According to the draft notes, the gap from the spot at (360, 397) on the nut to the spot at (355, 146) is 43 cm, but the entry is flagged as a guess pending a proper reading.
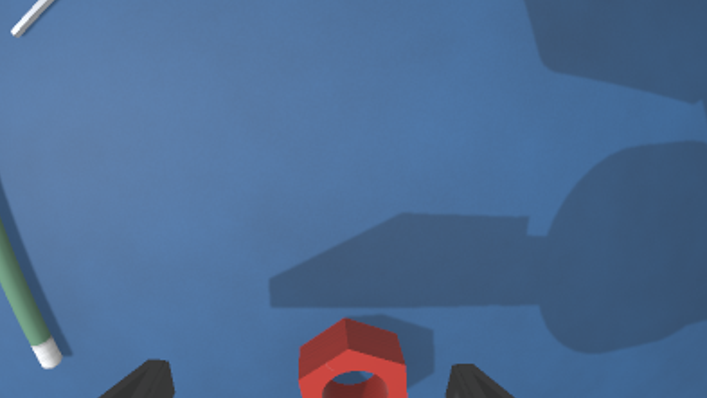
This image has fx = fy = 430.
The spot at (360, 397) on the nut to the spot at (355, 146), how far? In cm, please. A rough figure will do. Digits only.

8

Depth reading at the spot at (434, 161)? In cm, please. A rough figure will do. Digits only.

12

